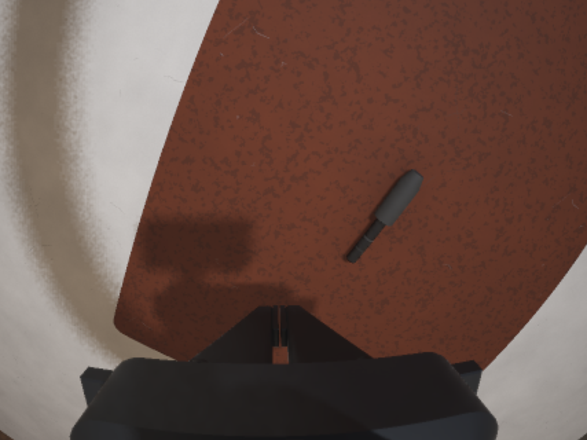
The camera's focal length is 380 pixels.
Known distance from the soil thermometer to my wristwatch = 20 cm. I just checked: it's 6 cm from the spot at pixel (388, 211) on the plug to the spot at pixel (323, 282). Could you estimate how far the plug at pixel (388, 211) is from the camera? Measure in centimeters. 18.3cm
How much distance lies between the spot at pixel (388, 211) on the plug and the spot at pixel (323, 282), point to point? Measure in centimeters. 6cm
